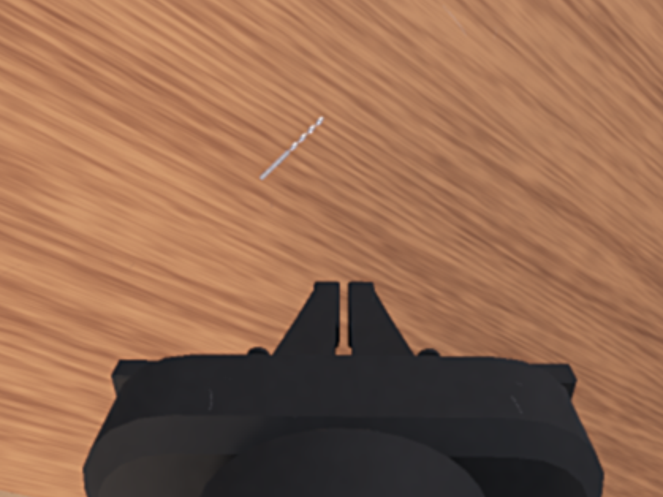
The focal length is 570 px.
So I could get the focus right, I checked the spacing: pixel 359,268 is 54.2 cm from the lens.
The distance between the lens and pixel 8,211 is 42.9 cm.
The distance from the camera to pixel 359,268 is 54.2 cm.
